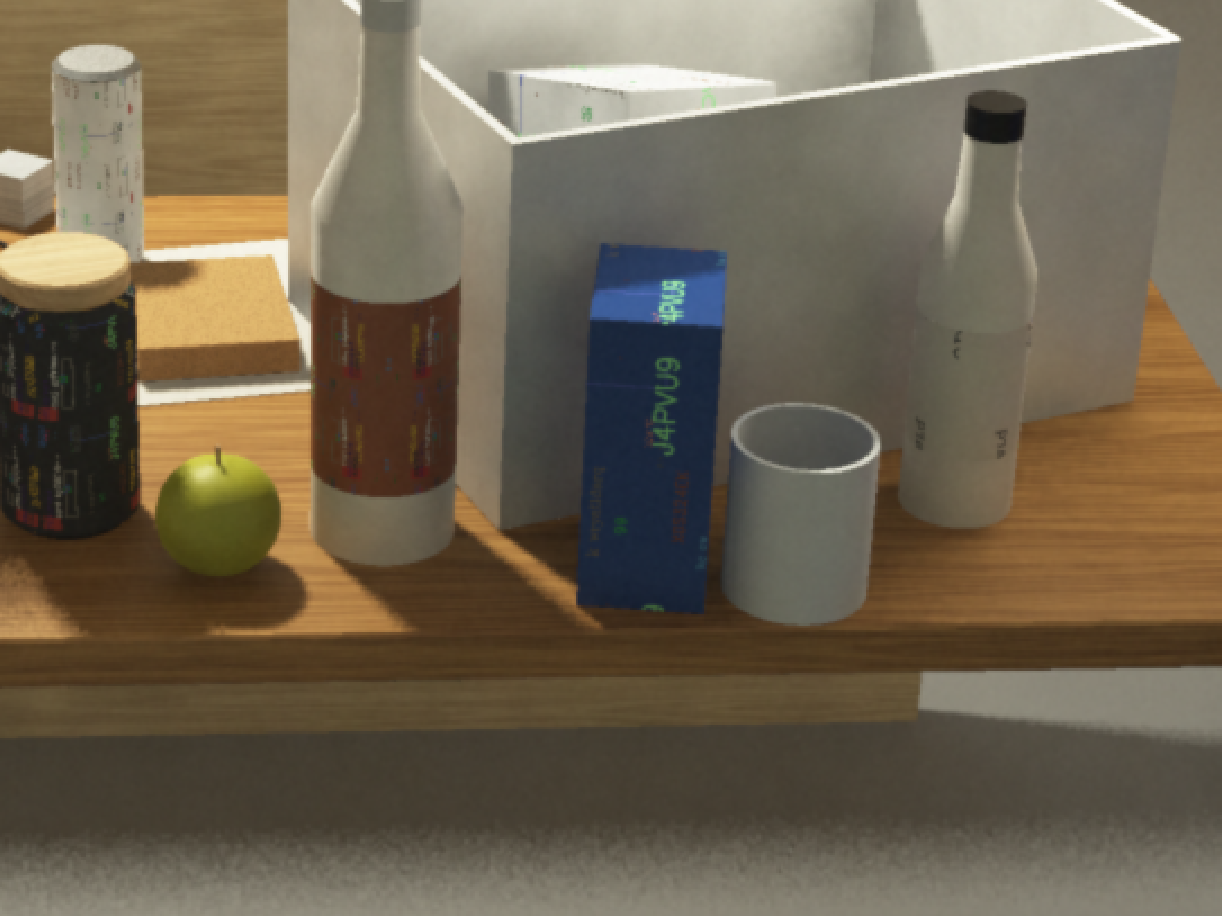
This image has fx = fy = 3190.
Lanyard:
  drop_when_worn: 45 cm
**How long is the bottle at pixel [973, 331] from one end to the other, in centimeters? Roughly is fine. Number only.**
24

